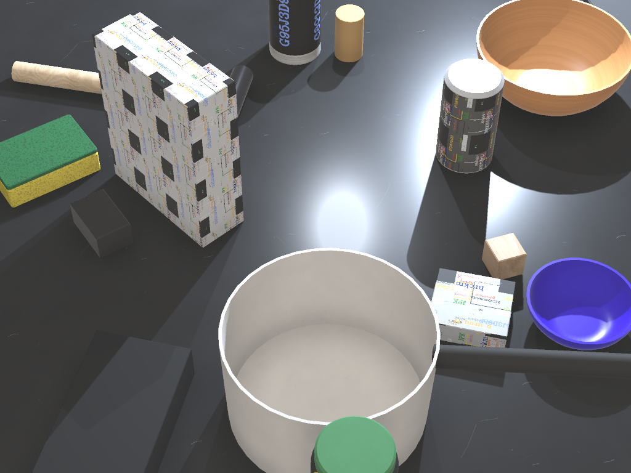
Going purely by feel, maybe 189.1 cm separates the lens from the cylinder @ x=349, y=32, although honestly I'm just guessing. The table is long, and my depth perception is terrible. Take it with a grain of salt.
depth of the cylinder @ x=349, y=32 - 145.7 cm
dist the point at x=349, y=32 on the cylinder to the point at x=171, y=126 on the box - 36.3 cm
